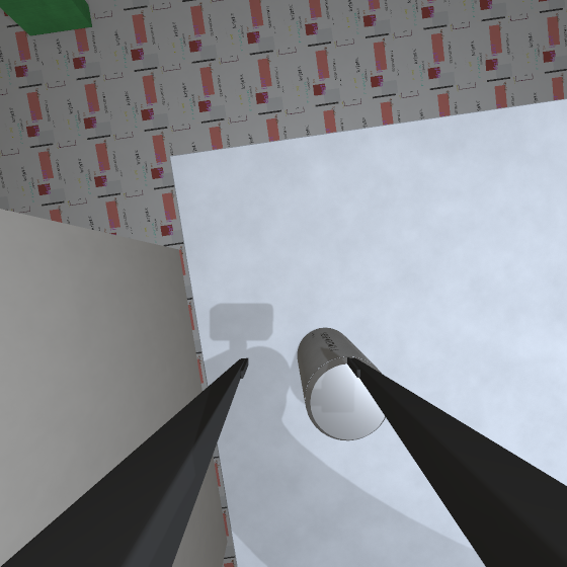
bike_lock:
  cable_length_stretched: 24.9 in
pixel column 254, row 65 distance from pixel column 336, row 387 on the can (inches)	54
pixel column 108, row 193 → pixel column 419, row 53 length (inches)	62
